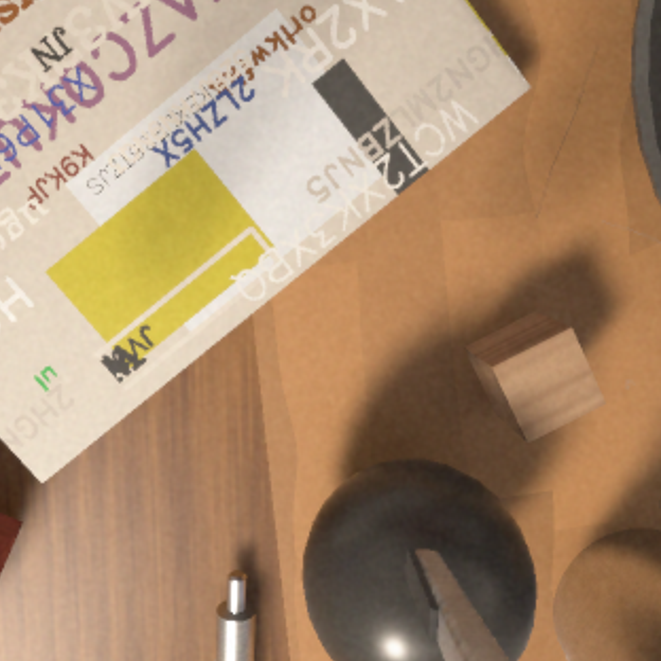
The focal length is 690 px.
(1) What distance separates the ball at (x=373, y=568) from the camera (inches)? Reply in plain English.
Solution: I'd say 6in.
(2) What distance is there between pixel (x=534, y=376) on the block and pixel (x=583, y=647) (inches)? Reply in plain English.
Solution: Looks like 3in.
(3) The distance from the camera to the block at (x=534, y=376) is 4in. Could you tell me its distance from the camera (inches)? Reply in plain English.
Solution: The stated value is 4in.
